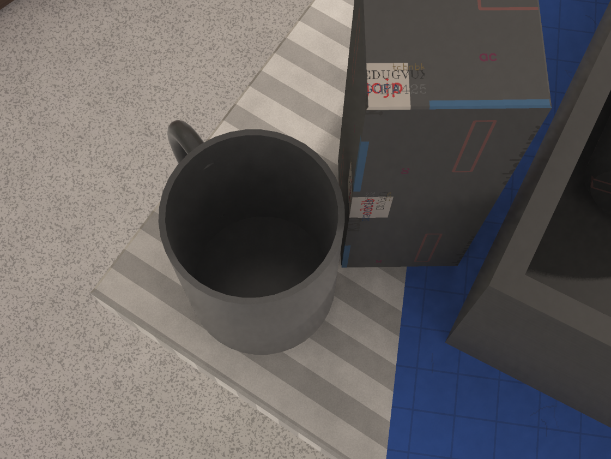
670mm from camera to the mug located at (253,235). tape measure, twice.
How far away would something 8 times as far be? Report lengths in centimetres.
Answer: 536 cm
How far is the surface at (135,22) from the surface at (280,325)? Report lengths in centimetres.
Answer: 151.5 cm
